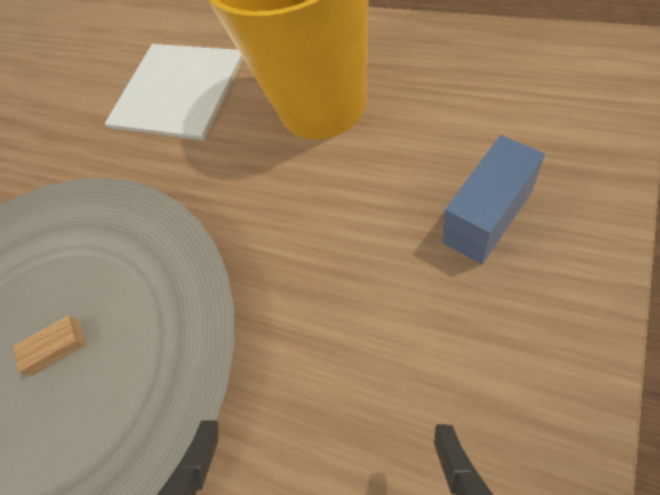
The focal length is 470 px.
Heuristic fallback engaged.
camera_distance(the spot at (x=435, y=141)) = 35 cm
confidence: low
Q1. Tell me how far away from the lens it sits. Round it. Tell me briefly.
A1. Depth: 30 cm.

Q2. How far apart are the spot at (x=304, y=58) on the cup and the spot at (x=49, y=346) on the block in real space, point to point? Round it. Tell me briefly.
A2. About 21 cm.

